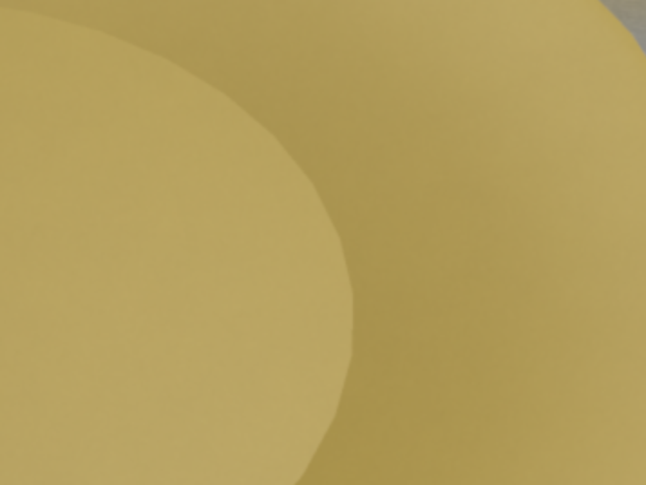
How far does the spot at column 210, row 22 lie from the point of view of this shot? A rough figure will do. approx. 19 in
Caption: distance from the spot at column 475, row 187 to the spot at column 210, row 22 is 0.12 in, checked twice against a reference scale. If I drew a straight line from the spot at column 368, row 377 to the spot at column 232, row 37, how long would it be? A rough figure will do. approx. 3 in
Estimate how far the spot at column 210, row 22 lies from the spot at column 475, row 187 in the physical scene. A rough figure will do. 0.12 in can't be right. It looks like about 2 in.
